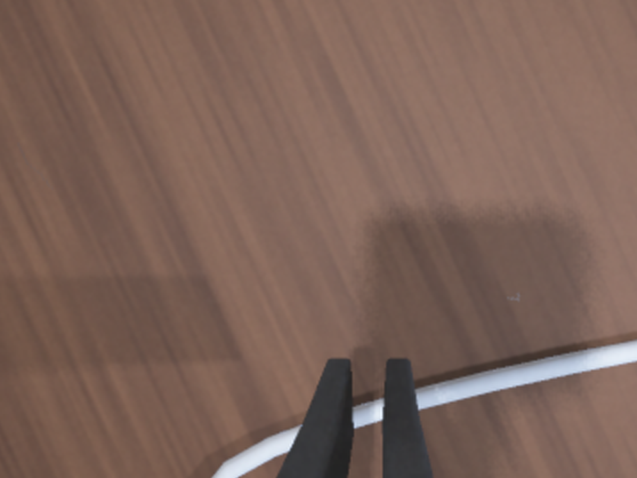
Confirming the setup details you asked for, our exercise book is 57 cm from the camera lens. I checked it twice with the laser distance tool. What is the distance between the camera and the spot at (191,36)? 19.8 cm
